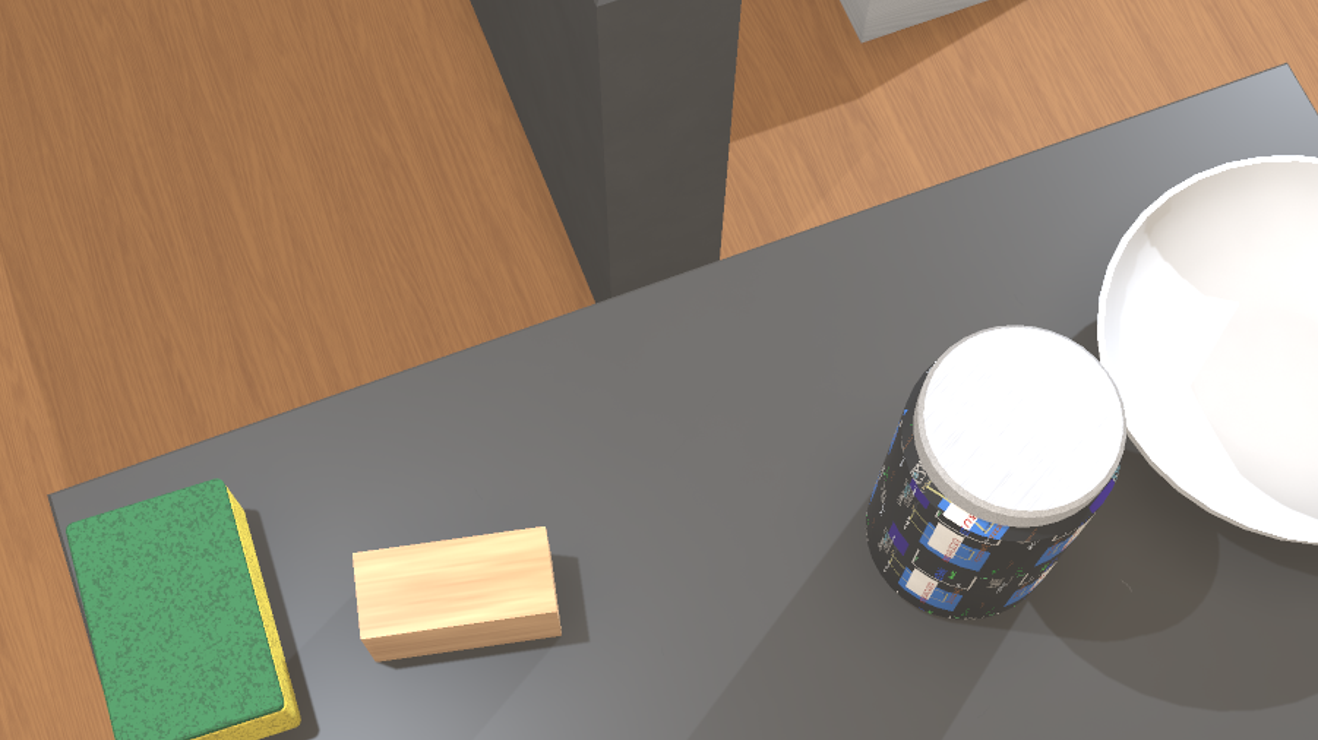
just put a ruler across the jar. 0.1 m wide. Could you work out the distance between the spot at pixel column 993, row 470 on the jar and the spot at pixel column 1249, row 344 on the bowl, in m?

0.284

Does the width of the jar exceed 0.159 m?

No

